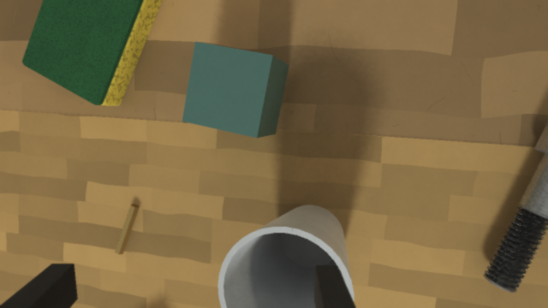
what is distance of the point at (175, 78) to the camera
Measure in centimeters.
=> About 30 cm.
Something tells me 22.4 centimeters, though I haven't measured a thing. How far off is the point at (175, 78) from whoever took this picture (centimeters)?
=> About 30 cm.
